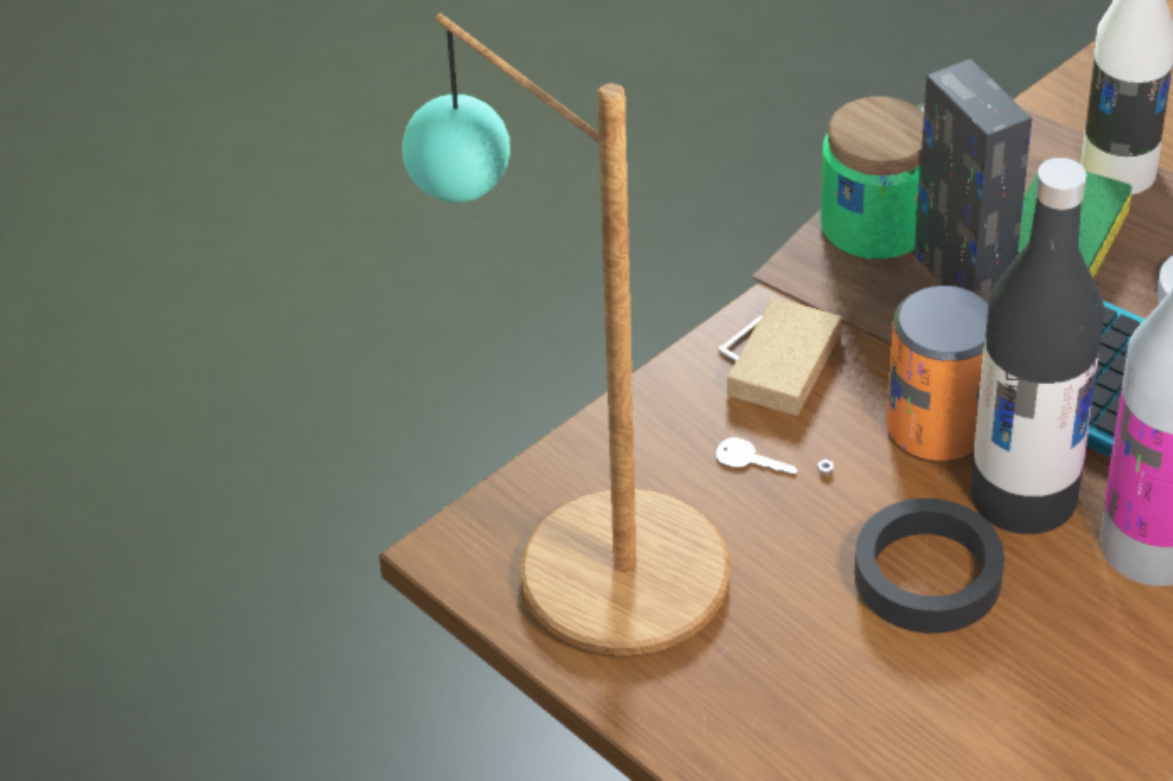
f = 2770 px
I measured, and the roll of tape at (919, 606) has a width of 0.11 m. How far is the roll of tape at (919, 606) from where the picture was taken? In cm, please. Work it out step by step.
Actual size ~ 11.0 cm (your figure)
Edges: (855, 565), (1002, 565)
Size in pixels = 1002 - 855 = 147 px
Depth = focal length * actual size / size in pixels = 2770 * 11.0 / 147 = 207.3 cm
